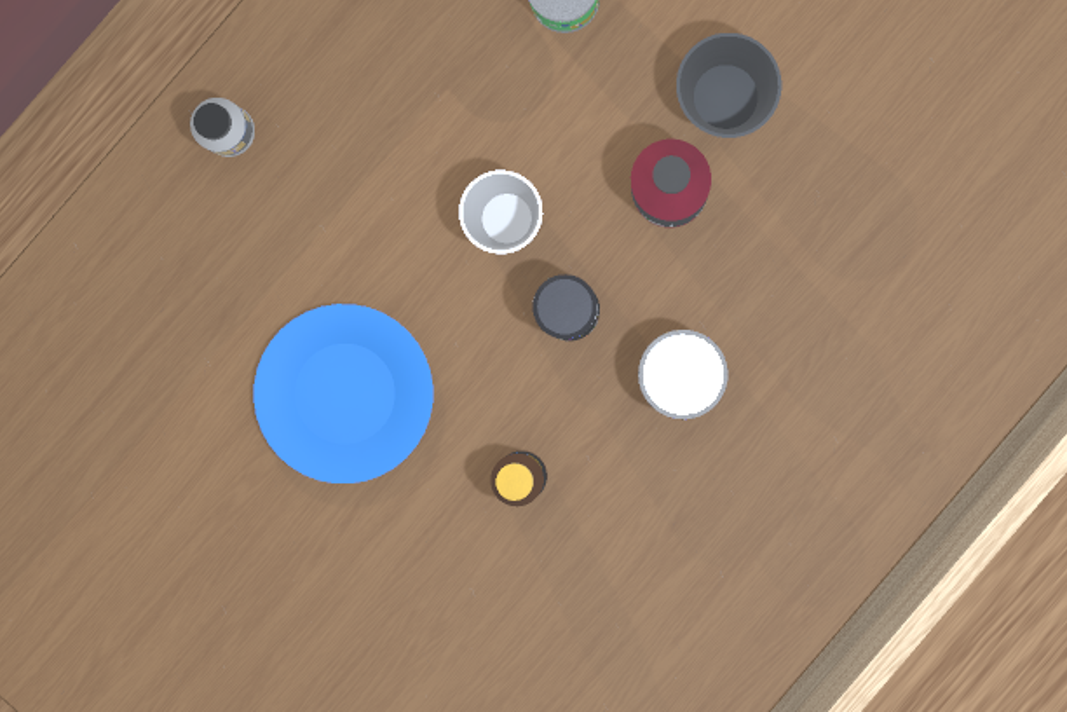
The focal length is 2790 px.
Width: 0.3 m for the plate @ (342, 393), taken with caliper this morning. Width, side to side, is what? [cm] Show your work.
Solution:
Physical size: about 30.0 cm (your figure)
No estimate is needed, so the answer is 30.0 cm.
